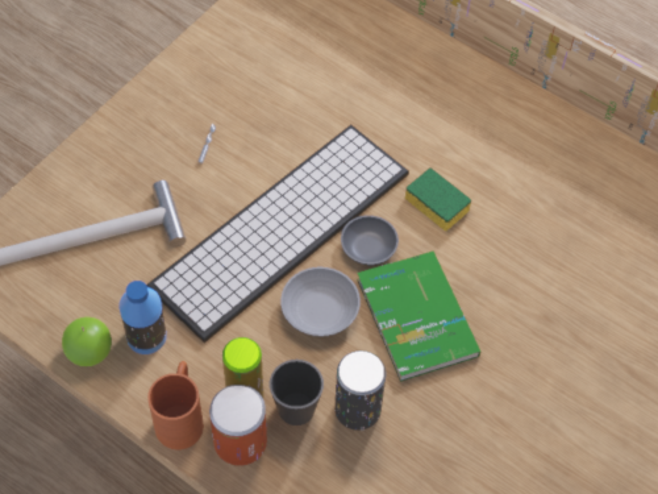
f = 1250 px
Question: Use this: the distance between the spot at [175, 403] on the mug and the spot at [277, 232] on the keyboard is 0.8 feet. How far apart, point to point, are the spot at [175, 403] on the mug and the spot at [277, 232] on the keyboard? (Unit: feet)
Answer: 0.8 feet.

